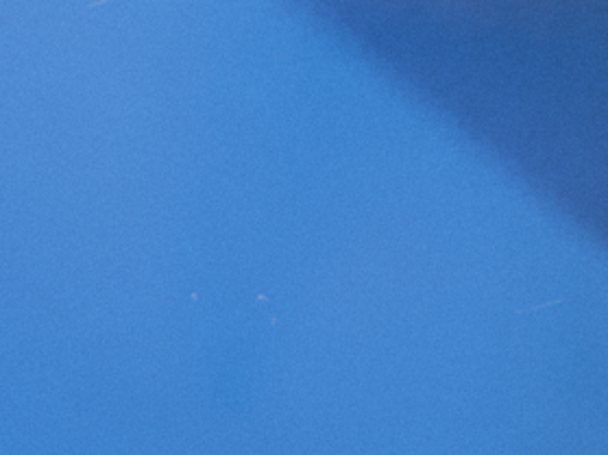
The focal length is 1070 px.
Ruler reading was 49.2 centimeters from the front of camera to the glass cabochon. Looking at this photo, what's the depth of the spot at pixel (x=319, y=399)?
14.1 centimeters
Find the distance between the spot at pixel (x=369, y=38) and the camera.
10.6 centimeters
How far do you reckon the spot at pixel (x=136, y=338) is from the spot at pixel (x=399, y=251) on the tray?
3.7 centimeters
